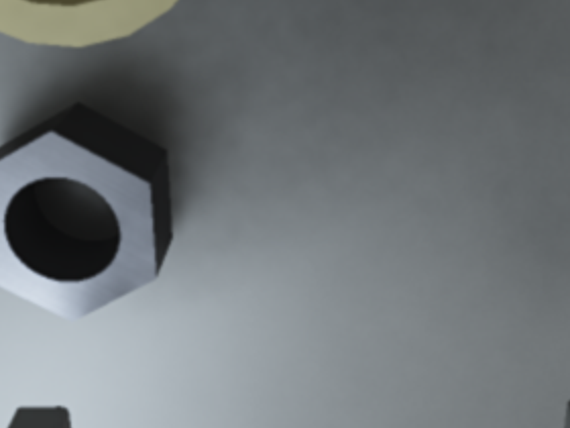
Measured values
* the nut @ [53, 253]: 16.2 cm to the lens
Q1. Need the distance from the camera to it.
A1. 16.2 cm.

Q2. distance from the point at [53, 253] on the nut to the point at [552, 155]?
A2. 9 cm.

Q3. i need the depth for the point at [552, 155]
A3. 15.7 cm.

